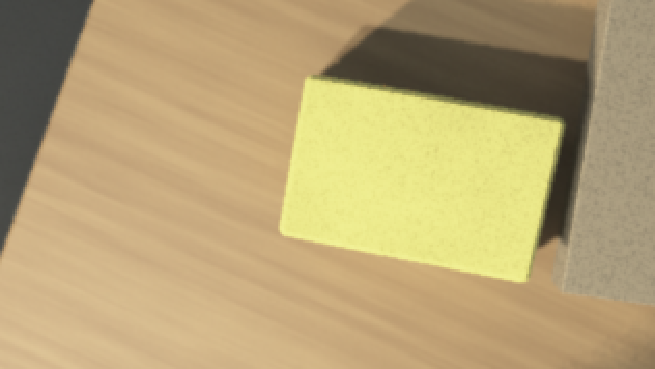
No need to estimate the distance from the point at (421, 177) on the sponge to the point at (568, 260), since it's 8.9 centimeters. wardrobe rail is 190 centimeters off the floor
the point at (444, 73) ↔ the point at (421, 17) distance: 3.3 centimeters
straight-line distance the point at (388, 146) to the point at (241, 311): 14.1 centimeters
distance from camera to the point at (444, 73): 47 centimeters
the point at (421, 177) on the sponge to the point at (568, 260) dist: 8.9 centimeters
